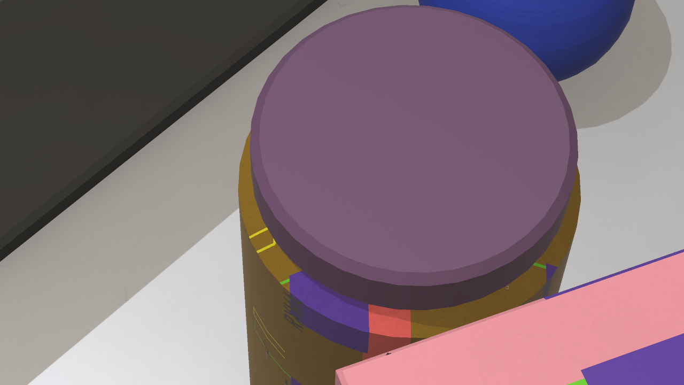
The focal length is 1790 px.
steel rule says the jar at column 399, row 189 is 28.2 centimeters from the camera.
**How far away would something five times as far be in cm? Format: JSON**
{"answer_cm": 141}

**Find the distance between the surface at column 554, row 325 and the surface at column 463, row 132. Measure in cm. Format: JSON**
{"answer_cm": 7.6}

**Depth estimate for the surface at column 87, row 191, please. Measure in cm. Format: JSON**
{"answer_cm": 41.1}

